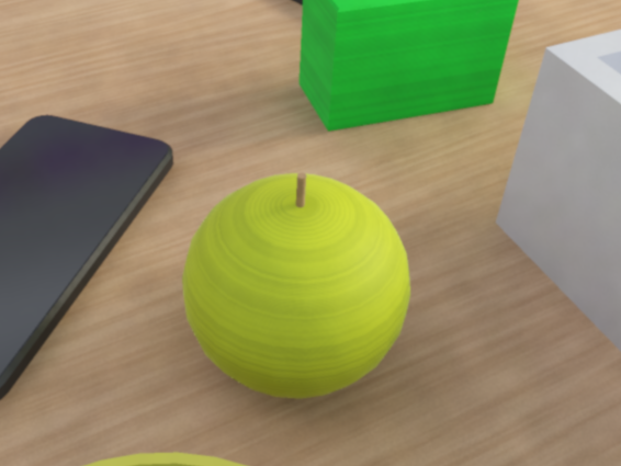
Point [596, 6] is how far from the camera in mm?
About 463 millimetres
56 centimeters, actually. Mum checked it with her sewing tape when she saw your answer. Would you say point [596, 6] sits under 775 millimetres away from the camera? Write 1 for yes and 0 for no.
1
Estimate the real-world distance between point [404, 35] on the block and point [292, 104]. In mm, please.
About 76 millimetres
